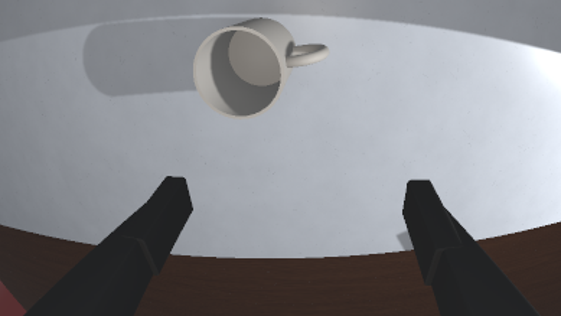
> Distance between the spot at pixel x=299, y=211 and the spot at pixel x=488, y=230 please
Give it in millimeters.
They're about 307 mm apart.
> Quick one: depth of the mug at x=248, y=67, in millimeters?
It's about 338 mm away.
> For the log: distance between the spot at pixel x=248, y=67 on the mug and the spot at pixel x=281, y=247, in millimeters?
~280 mm
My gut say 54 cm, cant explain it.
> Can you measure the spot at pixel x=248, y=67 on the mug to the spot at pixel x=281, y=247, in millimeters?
Around 280 mm, point to point.
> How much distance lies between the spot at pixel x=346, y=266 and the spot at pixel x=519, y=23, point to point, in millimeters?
Just about 1395 mm.
